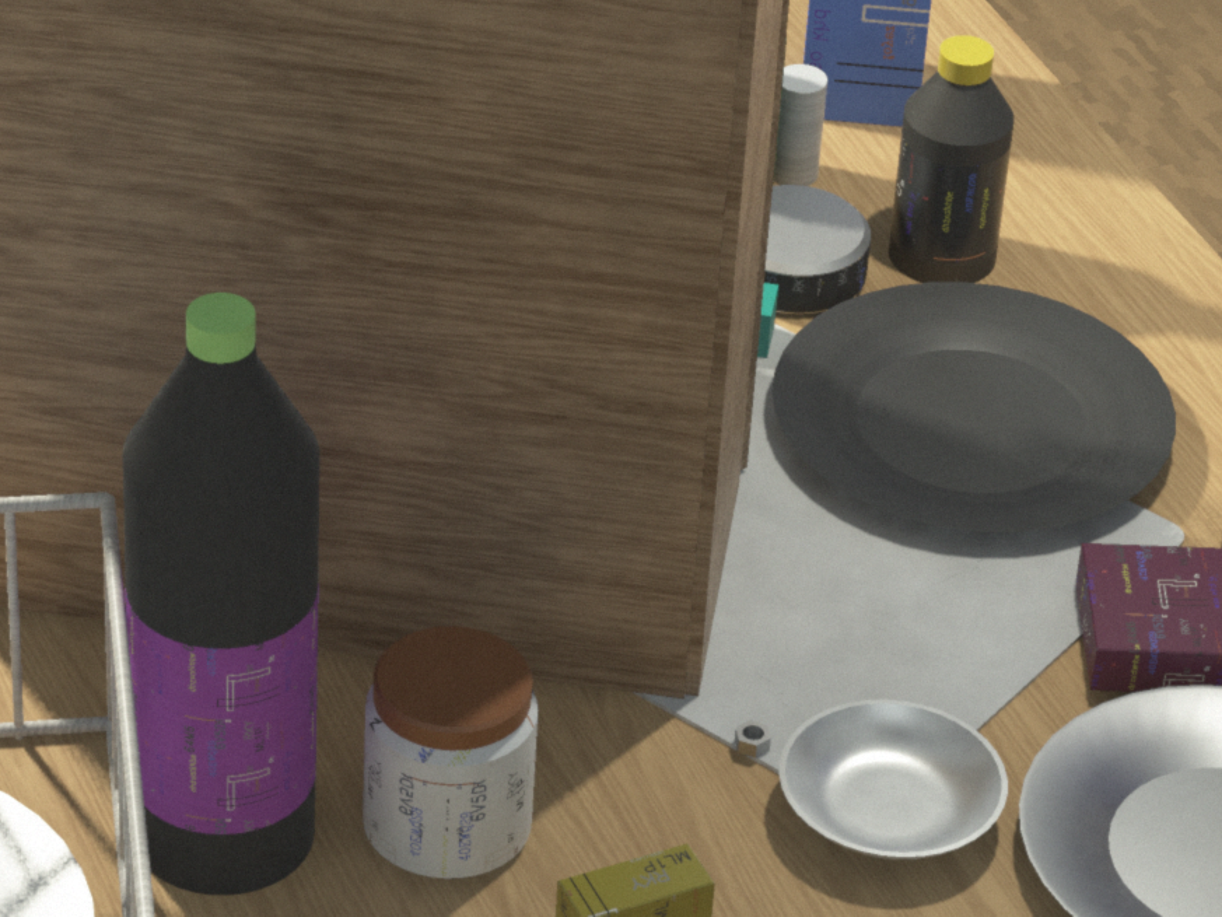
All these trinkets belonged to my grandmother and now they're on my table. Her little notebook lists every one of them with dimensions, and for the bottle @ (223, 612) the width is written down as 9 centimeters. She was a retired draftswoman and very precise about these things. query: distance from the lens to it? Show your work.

Real size ≈ 9.0 cm (as stated)
Opposite edges: (126, 594), (317, 594)
Size in pixels = 317 − 126 = 191 px
Focal length ≈ 4340 px
Depth = focal length × real size ÷ size in pixels = 4340 × 9.0 ÷ 191 = 204.5 cm
